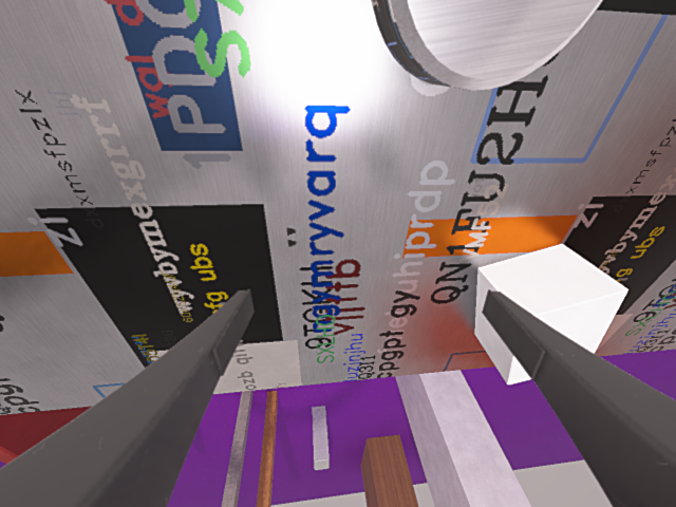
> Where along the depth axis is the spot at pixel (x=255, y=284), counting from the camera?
About 19.6 cm.
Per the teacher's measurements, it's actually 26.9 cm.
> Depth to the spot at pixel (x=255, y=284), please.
26.9 cm.
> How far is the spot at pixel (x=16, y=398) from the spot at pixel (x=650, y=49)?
About 71.5 cm.
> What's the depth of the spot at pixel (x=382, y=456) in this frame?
About 314 cm.
